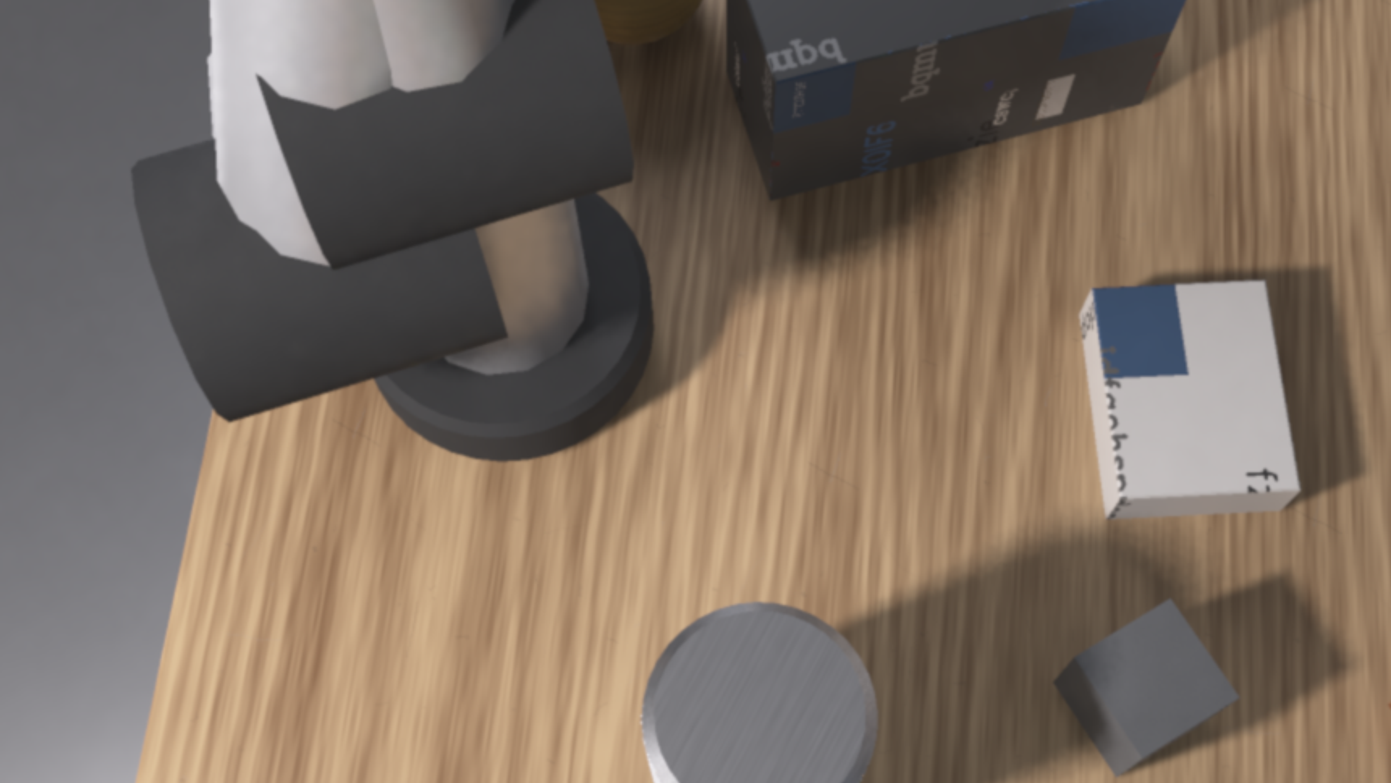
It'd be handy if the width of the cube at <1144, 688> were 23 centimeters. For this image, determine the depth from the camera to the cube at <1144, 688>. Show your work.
Actual size ≈ 5.3 cm
Edges: (1083, 727), (1202, 647)
Size in the image = sqrt((1202 - 1083)^2 + (727 - 647)^2) = 143 px
Focal length ≈ 1710 px
Depth = focal length * actual size / size in the image = 1710 * 5.3 / 143 = 63.4 cm
